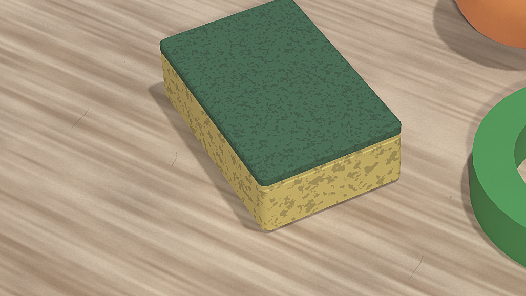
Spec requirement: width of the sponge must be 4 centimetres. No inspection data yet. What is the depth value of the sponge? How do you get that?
Real span ~ 8.0 cm
Endpoints: (211, 158), (347, 61)
Span in pixels = sqrt((347 - 211)**2 + (158 - 61)**2) = 167 px
Focal length ~ 1480 px
Depth = focal length * real span / span in pixels = 1480 * 8.0 / 167 = 70.9 cm
